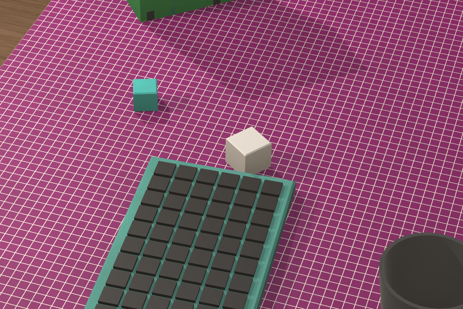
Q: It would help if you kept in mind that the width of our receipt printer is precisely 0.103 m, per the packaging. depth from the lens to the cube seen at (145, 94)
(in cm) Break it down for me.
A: Actual size ≈ 2.2 cm
Opposite edges: (133, 95), (157, 94)
Size in the image = √((157 − 133)² + (95 − 94)²) = 24 px
Focal length ≈ 1260 px
Depth = focal length × actual size ÷ size in the image = 1260 × 2.2 ÷ 24 = 115.5 cm
